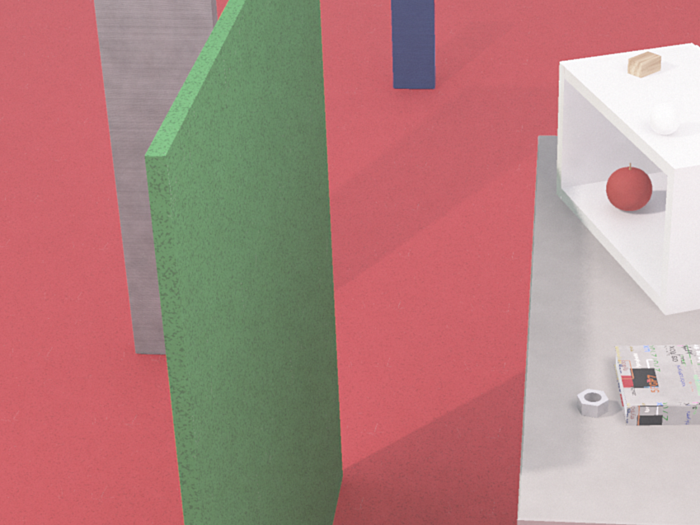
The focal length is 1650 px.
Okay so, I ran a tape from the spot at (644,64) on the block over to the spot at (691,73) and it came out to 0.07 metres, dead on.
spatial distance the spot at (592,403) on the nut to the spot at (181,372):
0.5 metres
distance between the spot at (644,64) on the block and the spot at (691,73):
0.07 metres
